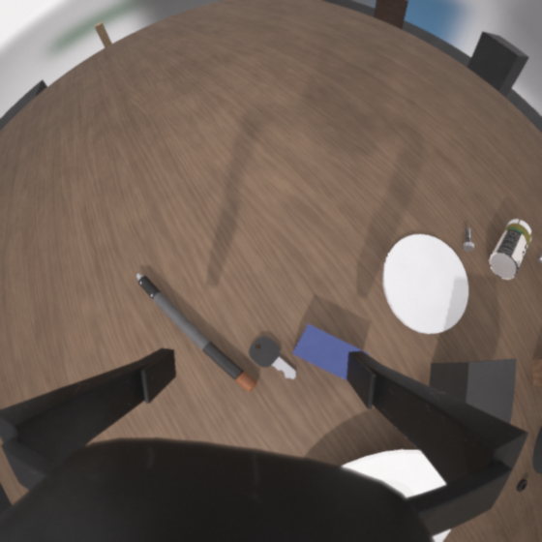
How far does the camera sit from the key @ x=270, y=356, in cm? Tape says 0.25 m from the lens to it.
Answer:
25
